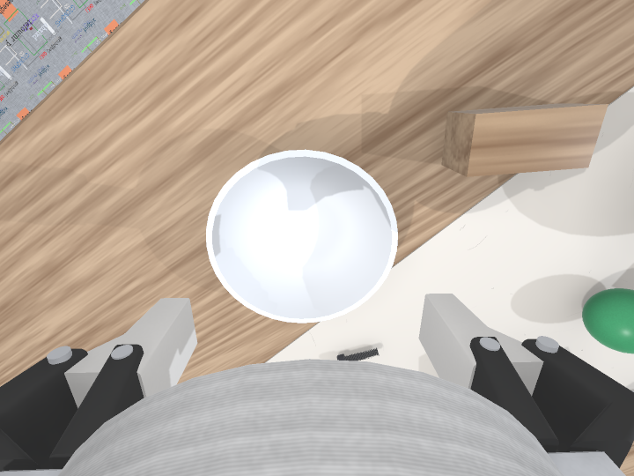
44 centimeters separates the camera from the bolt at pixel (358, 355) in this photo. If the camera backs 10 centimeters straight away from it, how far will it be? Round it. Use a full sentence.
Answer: It works out to 54 centimeters.
